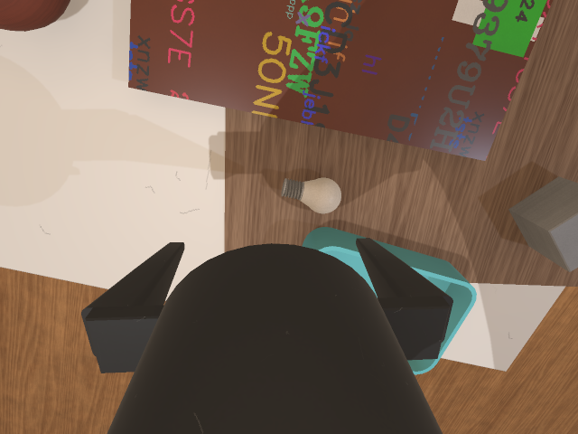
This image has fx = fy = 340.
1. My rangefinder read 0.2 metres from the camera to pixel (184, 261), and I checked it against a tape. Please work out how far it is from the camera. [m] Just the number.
0.2
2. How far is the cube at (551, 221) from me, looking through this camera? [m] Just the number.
0.173
